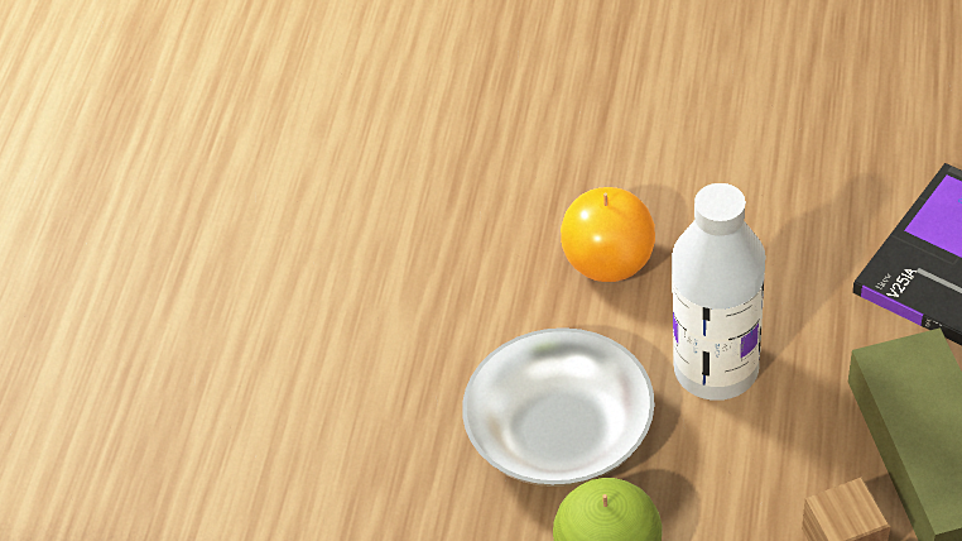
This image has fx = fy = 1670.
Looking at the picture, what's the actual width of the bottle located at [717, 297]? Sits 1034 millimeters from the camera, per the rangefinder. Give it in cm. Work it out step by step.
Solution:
Depth ≈ 103.4 cm, as given
Endpoints: (673, 291), (763, 291)
Apparent size = 763 - 673 = 90 px
Physical size = depth · apparent size / focal length = 103.4 · 90 / 1670 = 5.6 cm
